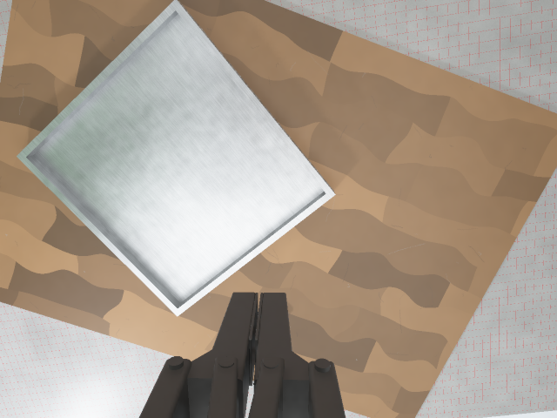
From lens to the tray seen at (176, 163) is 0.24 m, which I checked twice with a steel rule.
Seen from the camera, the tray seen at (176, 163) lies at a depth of 0.24 m.
